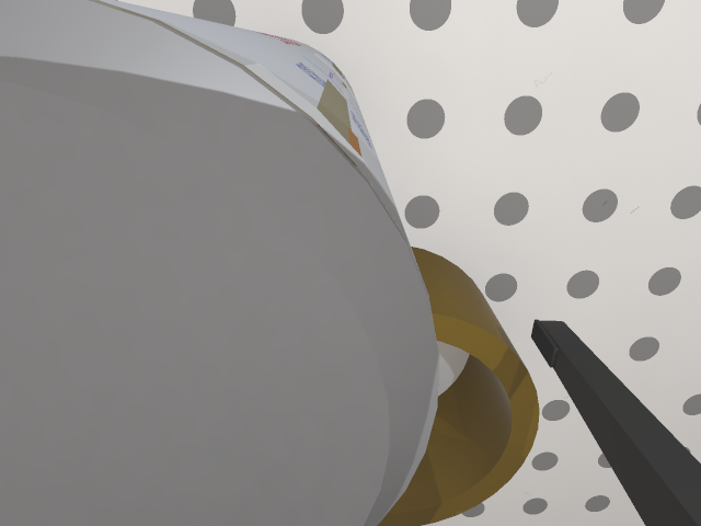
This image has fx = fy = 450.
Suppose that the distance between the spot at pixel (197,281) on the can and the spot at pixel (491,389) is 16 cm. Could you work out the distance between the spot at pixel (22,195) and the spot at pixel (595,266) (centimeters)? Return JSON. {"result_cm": 19}
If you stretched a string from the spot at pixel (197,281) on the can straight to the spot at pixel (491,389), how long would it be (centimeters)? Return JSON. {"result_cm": 16}
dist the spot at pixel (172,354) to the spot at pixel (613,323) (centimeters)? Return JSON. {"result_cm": 20.2}
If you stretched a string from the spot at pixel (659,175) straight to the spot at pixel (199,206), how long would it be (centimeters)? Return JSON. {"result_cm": 18.4}
